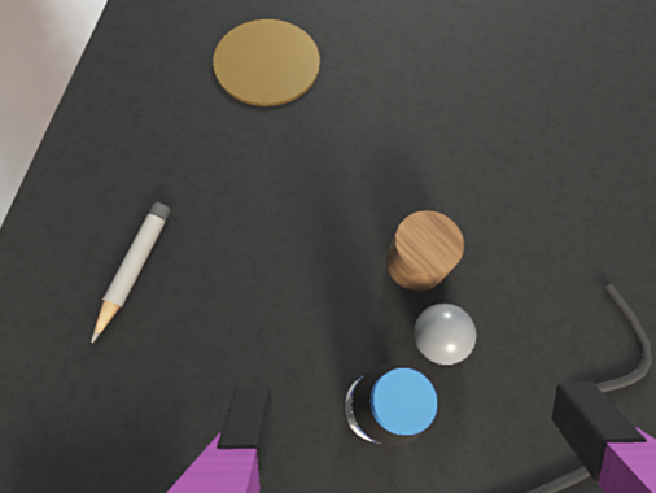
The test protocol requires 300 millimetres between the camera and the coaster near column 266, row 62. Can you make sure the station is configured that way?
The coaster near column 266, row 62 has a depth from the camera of 426 millimetres.
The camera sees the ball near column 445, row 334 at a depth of 300 millimetres.
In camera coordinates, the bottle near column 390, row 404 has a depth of 210 millimetres.
